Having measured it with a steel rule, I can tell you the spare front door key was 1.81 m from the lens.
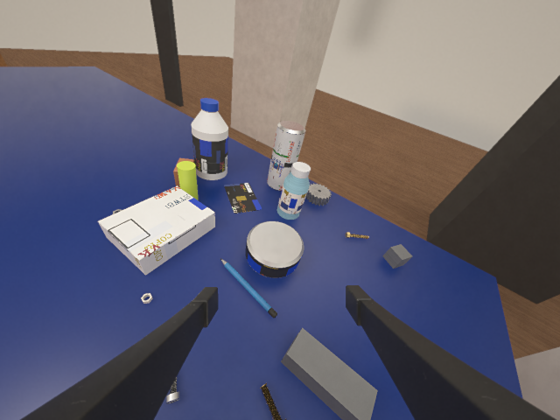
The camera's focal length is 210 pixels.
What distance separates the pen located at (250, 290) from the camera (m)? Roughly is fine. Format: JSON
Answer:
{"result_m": 0.27}
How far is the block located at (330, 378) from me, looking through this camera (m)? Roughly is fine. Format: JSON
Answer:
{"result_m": 0.2}
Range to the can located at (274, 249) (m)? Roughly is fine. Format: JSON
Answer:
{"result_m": 0.29}
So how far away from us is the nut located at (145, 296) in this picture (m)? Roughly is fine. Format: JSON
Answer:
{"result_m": 0.25}
